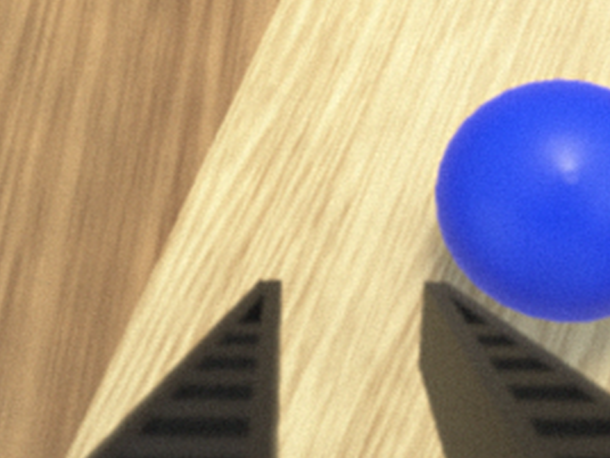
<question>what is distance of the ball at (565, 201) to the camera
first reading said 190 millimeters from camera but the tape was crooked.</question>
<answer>137 millimeters</answer>
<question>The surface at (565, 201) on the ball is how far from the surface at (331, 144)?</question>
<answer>98 millimeters</answer>
